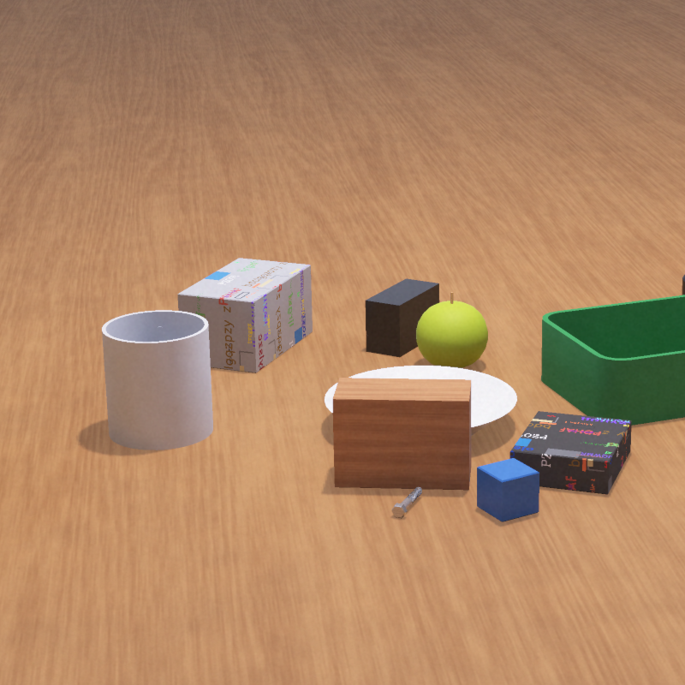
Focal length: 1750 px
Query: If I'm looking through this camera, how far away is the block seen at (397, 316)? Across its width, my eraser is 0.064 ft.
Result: 5.1 ft
